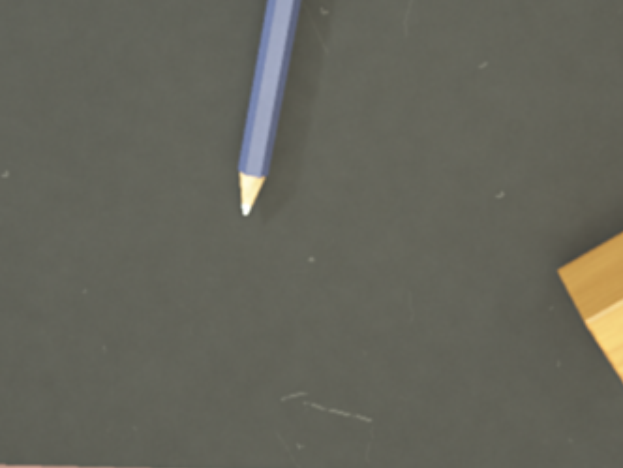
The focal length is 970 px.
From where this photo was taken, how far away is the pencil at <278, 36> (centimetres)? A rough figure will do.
28 centimetres
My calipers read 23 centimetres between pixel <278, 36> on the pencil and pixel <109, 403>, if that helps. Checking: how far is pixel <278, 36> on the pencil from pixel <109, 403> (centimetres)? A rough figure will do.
23 centimetres
